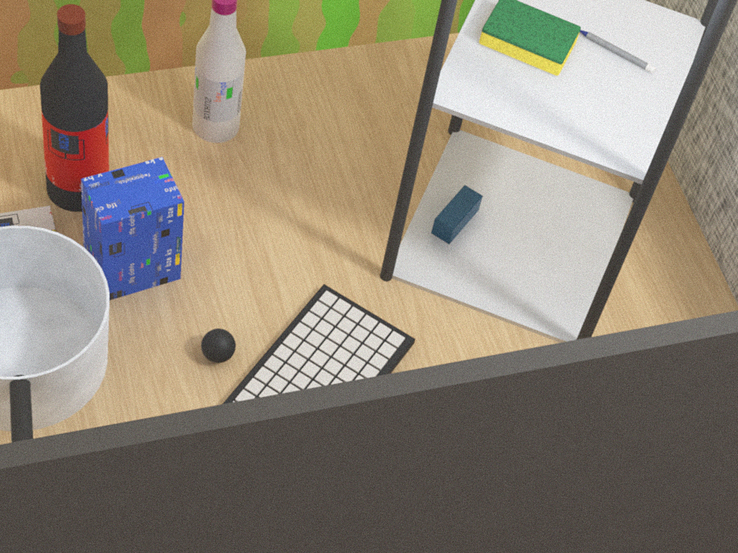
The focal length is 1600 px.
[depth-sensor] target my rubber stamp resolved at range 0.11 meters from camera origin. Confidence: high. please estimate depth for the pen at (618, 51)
1.75 meters.
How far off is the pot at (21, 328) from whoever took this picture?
Roughly 1.84 meters from the viewpoint.
